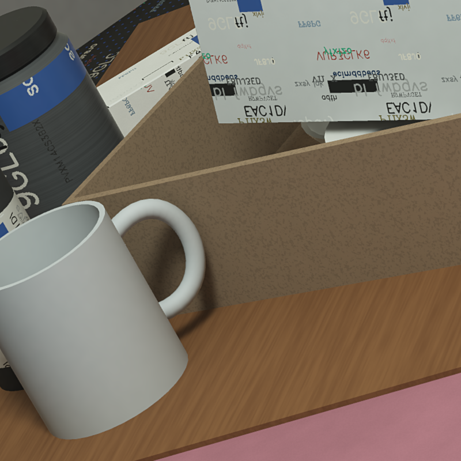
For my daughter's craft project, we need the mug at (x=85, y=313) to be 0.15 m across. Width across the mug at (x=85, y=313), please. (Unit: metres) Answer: 0.11
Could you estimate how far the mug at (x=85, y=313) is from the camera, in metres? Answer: 1.34
